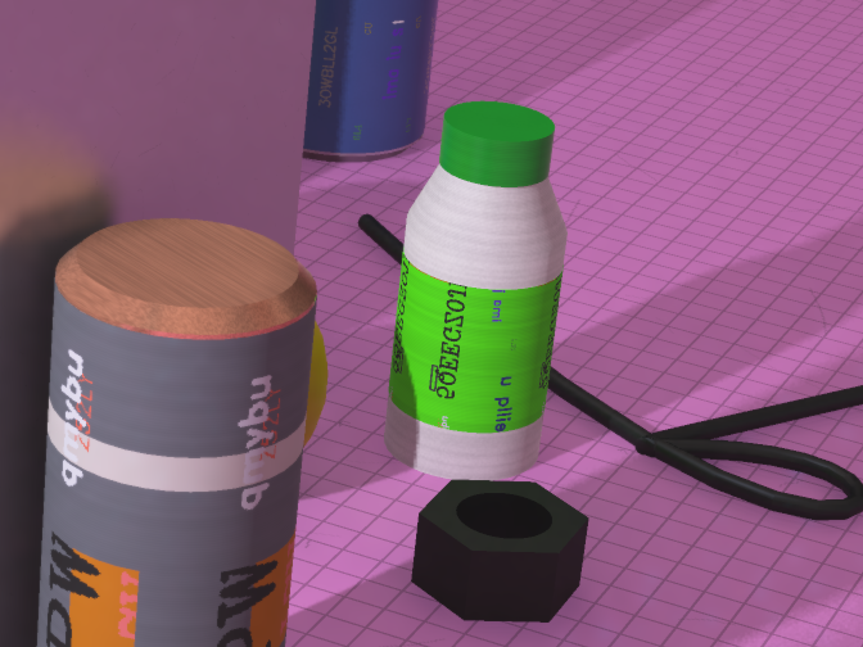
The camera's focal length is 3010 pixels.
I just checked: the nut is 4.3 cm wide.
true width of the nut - 4.3 cm
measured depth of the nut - 75.8 cm
